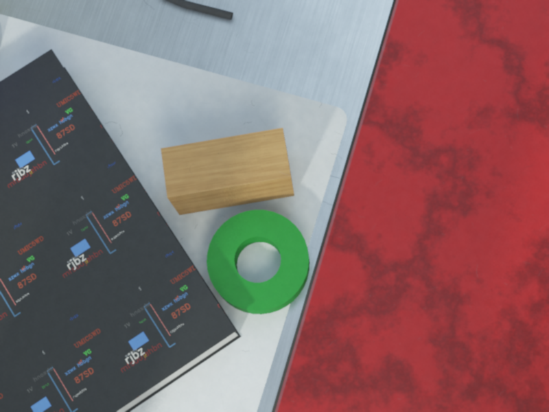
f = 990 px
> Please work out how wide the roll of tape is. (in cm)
7 cm
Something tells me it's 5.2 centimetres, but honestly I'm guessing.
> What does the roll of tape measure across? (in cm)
7 cm
